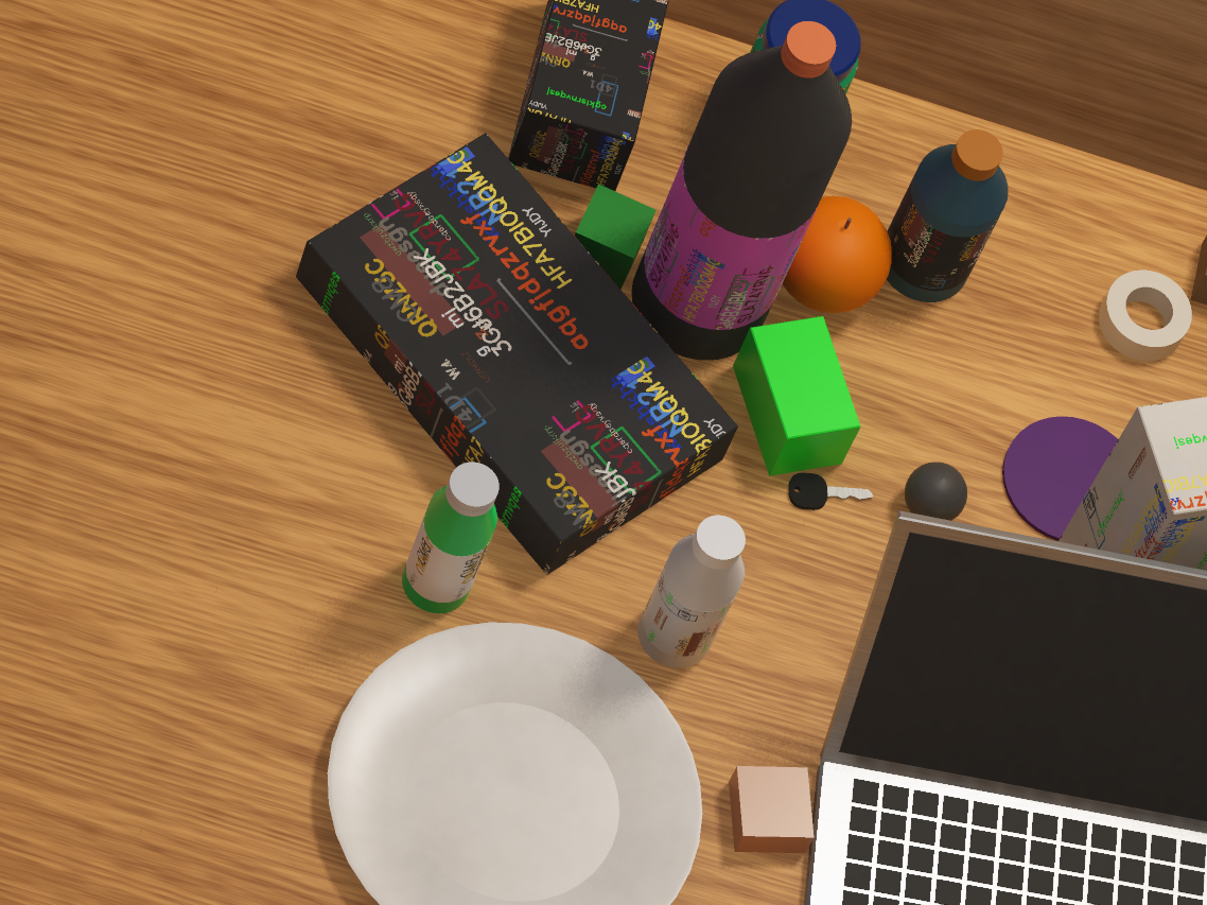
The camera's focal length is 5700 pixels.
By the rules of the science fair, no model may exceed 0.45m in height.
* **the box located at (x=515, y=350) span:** 0.26m
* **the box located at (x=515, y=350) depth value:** 3.55m
